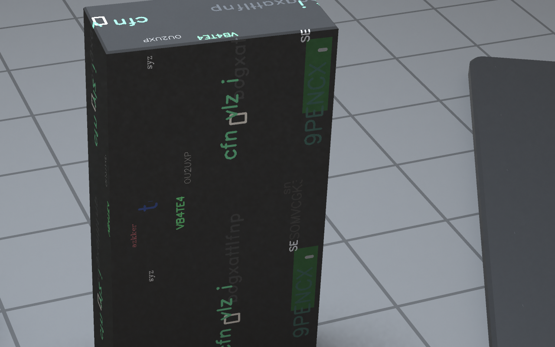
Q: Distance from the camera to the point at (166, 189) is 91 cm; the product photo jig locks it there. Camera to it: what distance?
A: 91 cm
